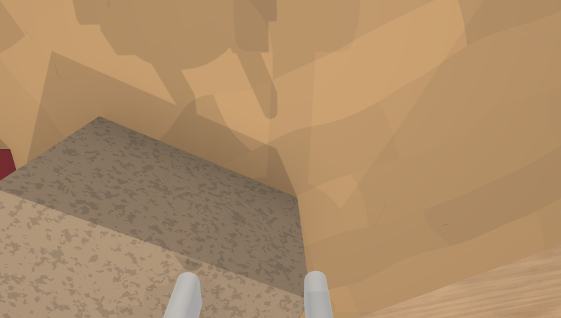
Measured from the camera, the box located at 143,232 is 14 centimetres away.
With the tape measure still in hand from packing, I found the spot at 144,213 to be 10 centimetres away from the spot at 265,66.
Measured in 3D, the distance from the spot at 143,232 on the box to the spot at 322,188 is 12 centimetres.
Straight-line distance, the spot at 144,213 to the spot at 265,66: 10 centimetres.
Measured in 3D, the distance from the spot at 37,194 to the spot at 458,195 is 23 centimetres.
